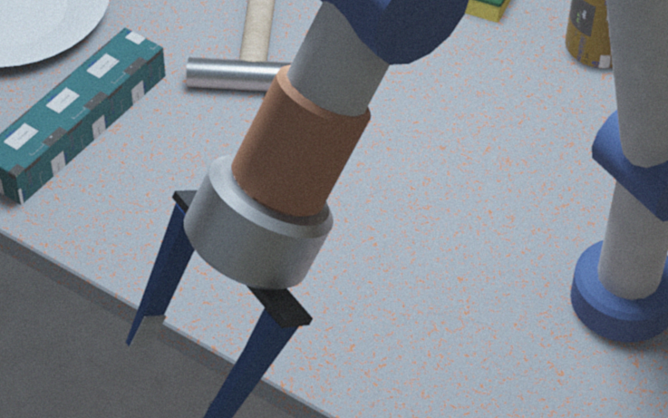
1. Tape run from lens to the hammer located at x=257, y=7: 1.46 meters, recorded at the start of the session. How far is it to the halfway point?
It works out to 0.73 meters.
